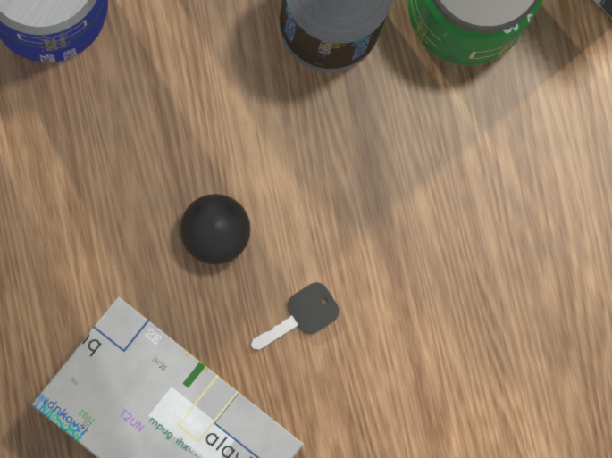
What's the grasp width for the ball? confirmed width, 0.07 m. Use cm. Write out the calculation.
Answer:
Actual size ≈ 7.0 cm (from the question)
So the width is 7.0 cm.
